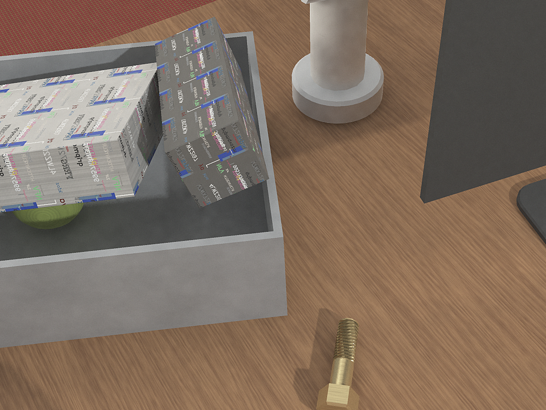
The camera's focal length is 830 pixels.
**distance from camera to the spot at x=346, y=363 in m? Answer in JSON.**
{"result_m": 0.742}

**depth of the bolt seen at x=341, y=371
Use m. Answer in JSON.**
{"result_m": 0.737}

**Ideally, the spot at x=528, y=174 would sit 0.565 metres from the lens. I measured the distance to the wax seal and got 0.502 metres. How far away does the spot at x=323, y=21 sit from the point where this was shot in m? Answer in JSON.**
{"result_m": 0.91}

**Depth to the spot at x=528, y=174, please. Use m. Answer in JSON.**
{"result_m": 0.921}

